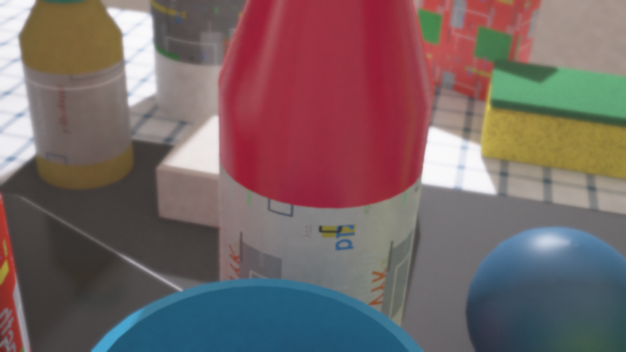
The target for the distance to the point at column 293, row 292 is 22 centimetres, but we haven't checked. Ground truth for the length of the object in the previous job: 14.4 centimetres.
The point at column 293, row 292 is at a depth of 19 centimetres.
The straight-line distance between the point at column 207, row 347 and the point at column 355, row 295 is 4.6 centimetres.
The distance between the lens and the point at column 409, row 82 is 19.5 centimetres.
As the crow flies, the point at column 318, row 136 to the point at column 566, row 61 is 68 centimetres.
